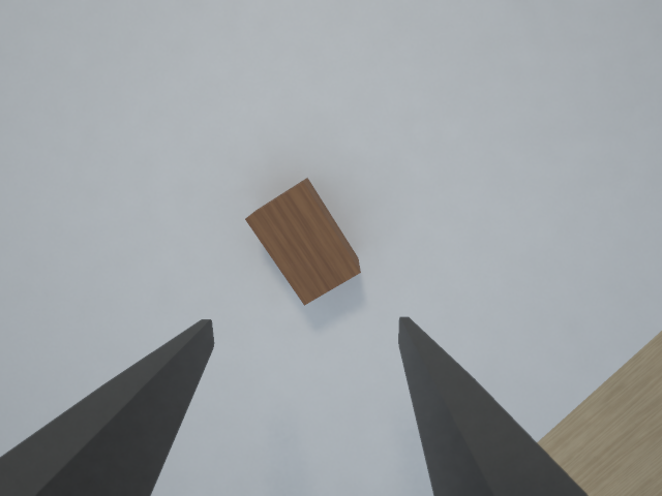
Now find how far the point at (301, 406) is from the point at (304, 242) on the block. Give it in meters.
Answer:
My estimate is 0.108 metres.
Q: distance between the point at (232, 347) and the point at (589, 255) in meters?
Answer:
It comes to 0.199 metres.
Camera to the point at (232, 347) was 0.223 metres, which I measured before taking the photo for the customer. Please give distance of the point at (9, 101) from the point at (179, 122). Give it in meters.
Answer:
0.081 metres
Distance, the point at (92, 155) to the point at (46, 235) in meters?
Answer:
Straight line: 0.051 metres.
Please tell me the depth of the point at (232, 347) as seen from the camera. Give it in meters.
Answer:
The camera is 0.223 metres from the point at (232, 347).
